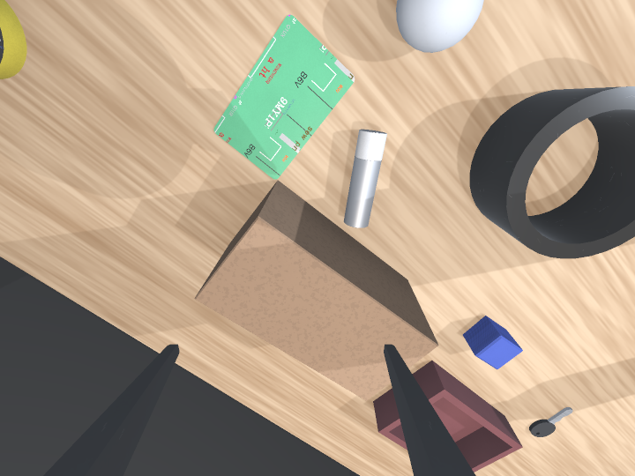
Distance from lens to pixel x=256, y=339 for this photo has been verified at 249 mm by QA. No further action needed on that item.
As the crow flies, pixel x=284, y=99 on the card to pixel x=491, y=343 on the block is 217 mm.
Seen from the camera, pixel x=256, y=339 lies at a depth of 249 mm.
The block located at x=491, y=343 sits 217 mm from the camera.
